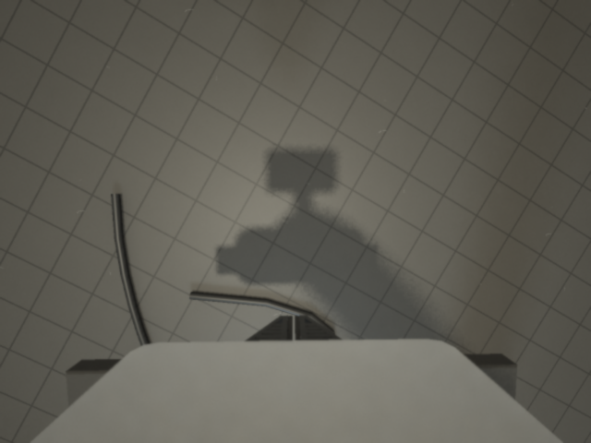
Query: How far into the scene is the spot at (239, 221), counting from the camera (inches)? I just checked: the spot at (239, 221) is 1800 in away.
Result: 1800 in can't be right. It looks like about 7.8 in.
